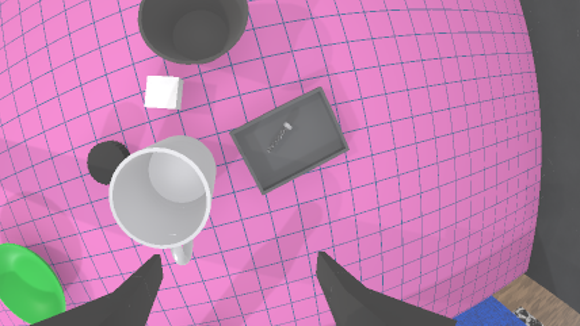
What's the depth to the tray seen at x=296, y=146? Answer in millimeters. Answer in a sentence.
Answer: Seen from the camera, the tray seen at x=296, y=146 lies at a depth of 320 millimetres.
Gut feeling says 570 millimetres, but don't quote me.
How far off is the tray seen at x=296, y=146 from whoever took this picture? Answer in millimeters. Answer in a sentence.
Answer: The camera depth at the tray seen at x=296, y=146 is 320 millimetres.
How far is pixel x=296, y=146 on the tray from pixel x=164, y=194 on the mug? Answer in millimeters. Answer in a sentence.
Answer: A straight line from pixel x=296, y=146 on the tray to pixel x=164, y=194 on the mug would be 153 millimetres long.
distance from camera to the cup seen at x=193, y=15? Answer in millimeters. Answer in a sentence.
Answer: The cup seen at x=193, y=15 sits 272 millimetres from the camera.
